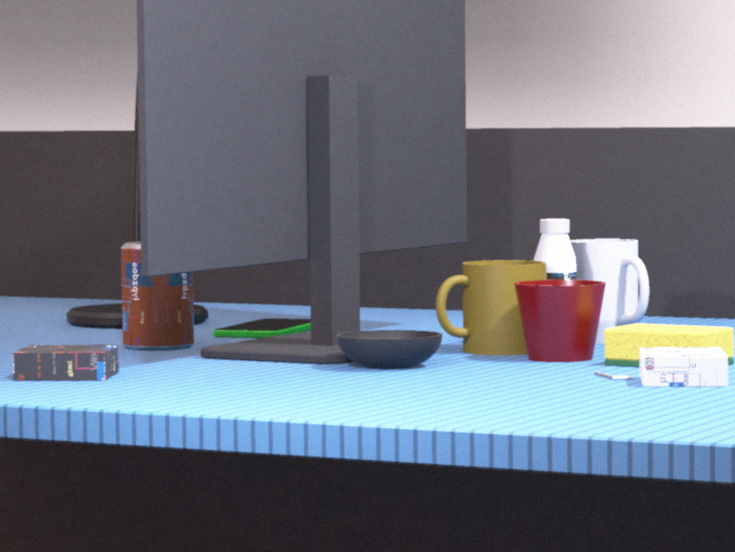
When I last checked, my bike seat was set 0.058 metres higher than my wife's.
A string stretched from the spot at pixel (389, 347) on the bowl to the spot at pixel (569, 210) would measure 0.7 metres.
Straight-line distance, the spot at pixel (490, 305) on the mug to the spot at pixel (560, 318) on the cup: 0.11 metres.
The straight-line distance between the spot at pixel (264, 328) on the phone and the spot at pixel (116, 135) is 0.63 metres.
